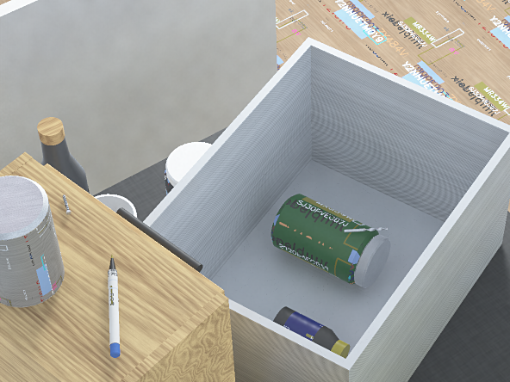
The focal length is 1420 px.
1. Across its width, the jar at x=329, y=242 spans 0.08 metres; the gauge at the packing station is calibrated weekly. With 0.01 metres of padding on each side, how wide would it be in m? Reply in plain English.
Going by the figure you gave, it's 0.1 metres.
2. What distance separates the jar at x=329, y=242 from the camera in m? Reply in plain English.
Along the camera's viewing axis, the jar at x=329, y=242 is 1.89 metres out.
